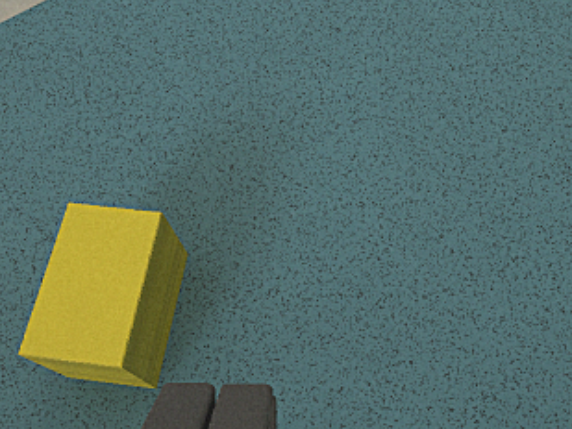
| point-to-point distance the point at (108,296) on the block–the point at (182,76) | 15.9 cm |
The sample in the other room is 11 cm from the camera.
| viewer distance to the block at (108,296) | 25.7 cm |
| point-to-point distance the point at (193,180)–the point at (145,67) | 8.4 cm |
